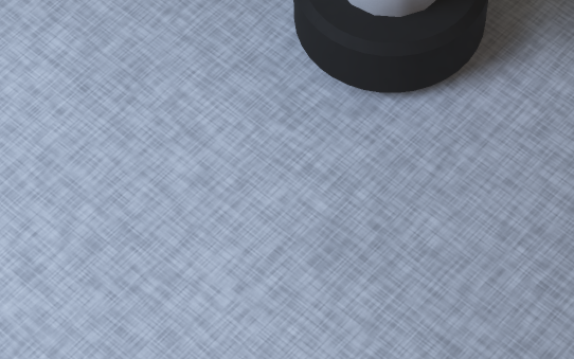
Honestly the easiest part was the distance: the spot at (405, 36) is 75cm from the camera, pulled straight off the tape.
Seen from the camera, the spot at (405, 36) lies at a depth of 75cm.
